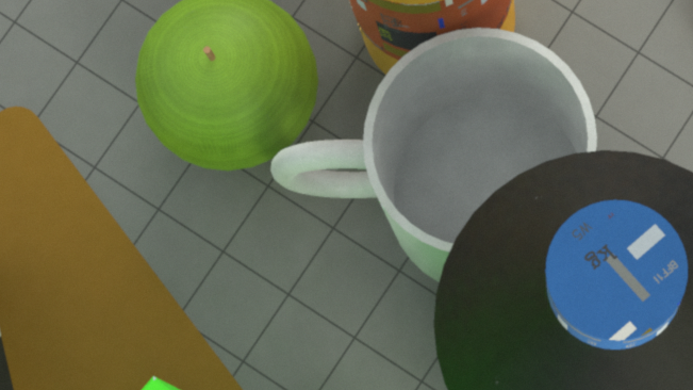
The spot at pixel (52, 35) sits 0.753 meters from the camera.
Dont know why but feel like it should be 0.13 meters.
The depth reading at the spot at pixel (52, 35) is 0.753 meters.
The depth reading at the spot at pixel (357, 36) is 0.739 meters.
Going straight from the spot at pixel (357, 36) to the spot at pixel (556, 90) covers 0.102 meters.
